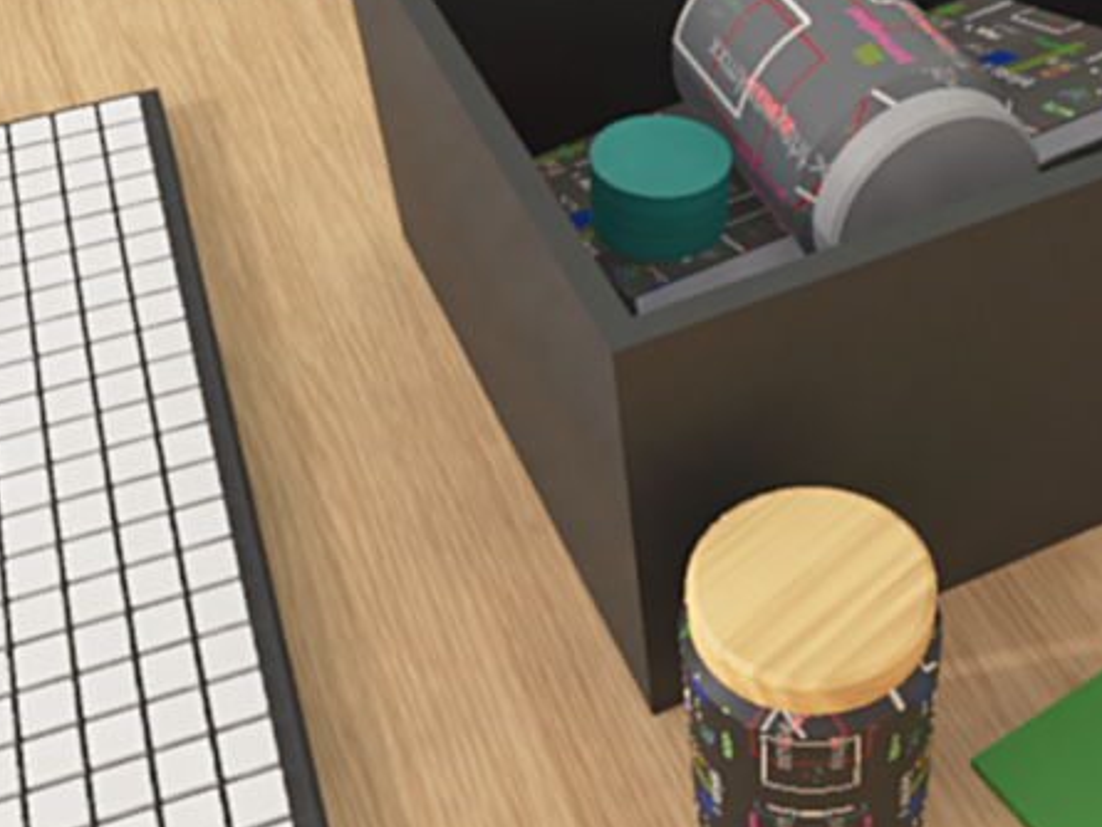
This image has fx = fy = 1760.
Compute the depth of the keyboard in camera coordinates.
The depth is 600 mm.
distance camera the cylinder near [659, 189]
Depth: 538 mm.
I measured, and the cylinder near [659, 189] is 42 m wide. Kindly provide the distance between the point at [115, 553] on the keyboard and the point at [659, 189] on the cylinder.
Straight line: 232 mm.
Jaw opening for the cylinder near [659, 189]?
It looks closer to 42 mm, so I'd double-check that 42 m.
